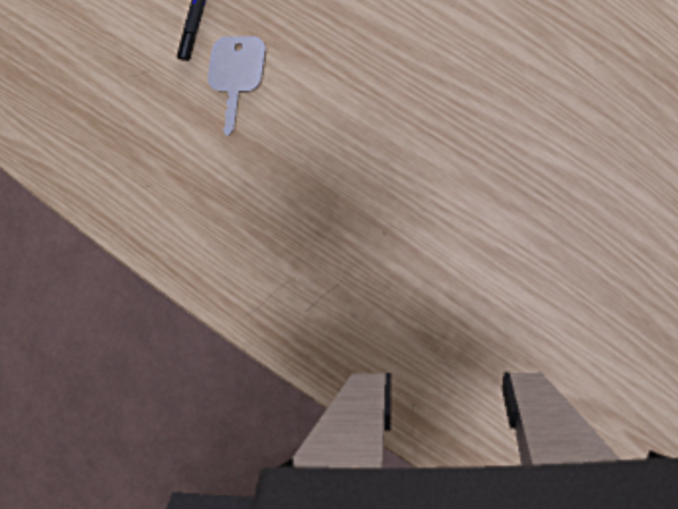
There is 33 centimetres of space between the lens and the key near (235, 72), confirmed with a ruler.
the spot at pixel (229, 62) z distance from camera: 33 centimetres
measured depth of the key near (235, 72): 33 centimetres
